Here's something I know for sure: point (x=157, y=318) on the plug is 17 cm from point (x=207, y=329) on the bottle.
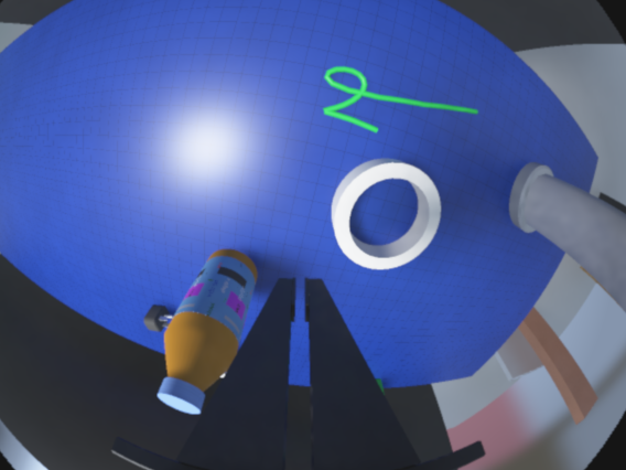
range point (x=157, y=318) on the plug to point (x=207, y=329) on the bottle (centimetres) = 17
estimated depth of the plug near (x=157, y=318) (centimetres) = 23.7
